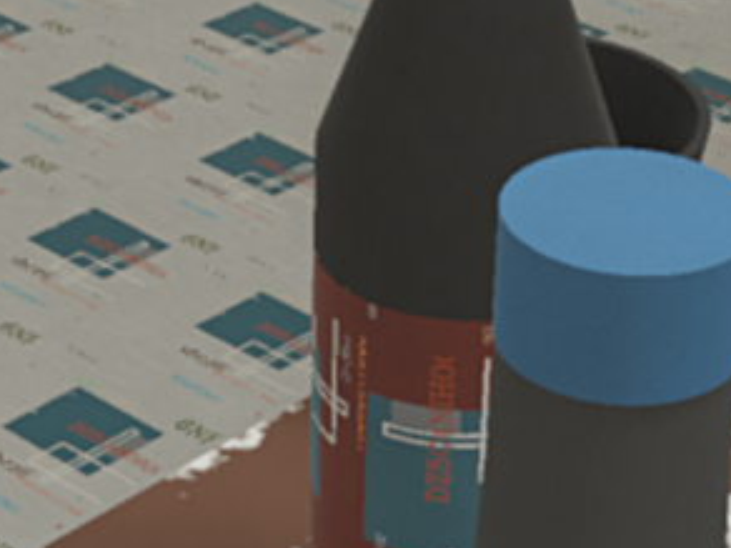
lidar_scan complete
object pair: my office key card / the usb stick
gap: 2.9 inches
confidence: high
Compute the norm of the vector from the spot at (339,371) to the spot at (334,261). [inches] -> 1 inch.
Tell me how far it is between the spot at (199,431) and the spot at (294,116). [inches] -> 22.1 inches.
